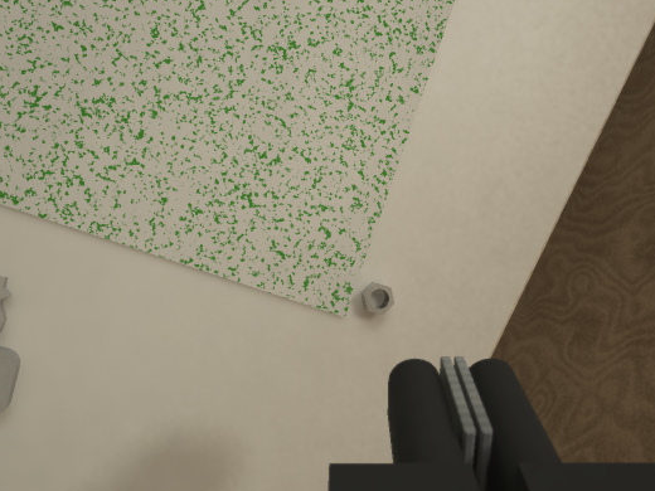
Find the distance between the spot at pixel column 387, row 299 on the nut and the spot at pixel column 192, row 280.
6 centimeters

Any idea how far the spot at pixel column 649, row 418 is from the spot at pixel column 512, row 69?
25 centimeters

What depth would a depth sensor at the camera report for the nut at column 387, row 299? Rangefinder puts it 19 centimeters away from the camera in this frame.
19 centimeters

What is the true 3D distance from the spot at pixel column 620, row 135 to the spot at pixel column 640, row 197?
9 centimeters

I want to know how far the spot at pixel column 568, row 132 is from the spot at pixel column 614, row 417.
24 centimeters

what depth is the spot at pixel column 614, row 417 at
36 centimeters

